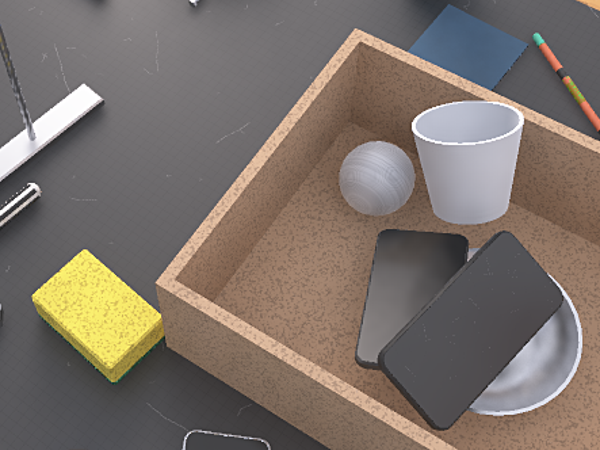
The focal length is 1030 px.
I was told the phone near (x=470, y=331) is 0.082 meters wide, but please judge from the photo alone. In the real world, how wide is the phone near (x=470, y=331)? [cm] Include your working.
Depth ~ 78.0 cm
Edge pixels: (434, 294), (506, 364)
Apparent span = sqrt((506 - 434)**2 + (364 - 294)**2) = 100 px
Real span = depth * apparent span / focal length = 78.0 * 100 / 1030 = 7.6 cm
